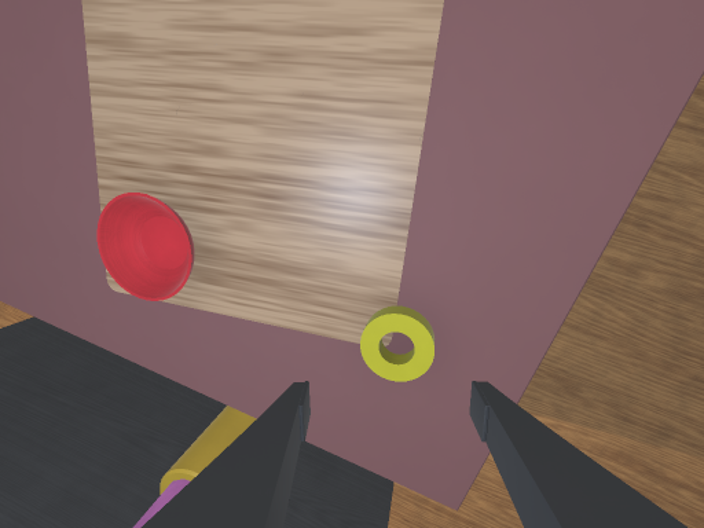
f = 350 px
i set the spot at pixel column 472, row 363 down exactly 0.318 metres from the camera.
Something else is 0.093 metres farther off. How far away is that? 0.411 metres
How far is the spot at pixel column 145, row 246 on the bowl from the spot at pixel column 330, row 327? 0.212 metres
